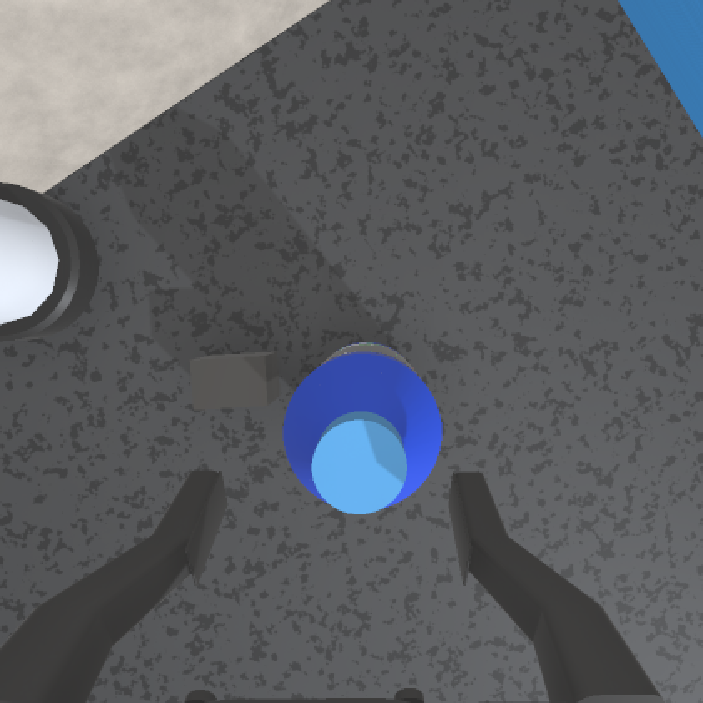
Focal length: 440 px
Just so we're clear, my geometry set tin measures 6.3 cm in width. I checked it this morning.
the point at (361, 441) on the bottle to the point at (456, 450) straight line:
15.4 cm
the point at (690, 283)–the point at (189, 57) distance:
71.8 cm
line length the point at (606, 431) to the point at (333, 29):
30.1 cm
